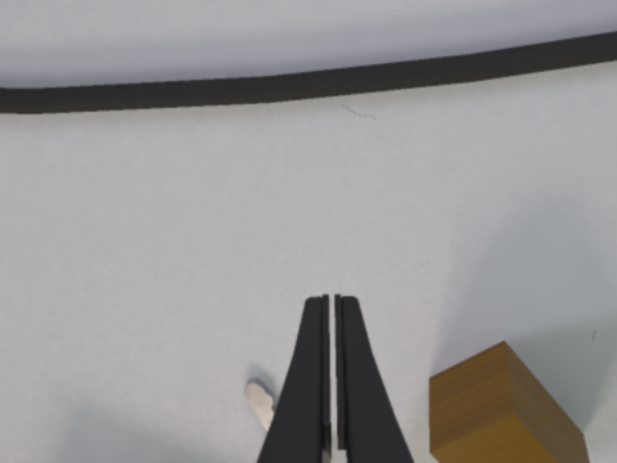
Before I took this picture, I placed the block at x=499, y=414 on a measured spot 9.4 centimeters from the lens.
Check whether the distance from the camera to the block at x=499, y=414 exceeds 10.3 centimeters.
no
